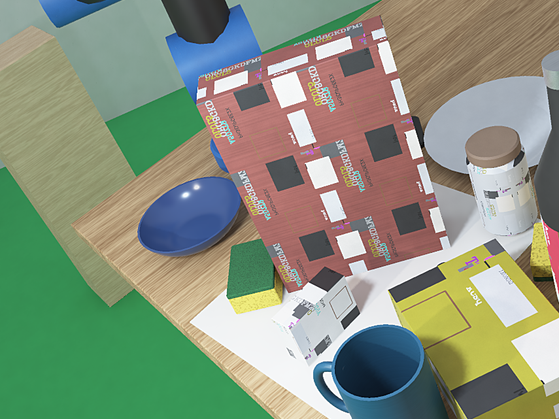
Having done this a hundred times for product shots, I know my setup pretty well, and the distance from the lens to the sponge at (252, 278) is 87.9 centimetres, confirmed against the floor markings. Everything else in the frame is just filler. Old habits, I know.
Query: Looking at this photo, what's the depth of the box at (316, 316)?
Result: approx. 78.6 centimetres
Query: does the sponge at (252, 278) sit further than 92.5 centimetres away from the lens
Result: no
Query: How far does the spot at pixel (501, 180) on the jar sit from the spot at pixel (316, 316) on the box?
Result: approx. 21.6 centimetres
